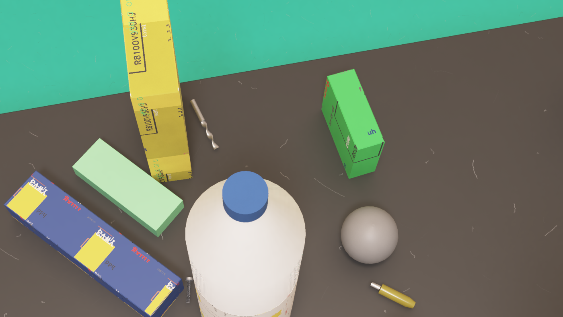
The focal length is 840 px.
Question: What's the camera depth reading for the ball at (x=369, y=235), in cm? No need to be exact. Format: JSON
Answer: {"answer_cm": 81}

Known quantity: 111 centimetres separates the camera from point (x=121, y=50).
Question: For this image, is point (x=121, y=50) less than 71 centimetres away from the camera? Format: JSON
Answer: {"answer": false}

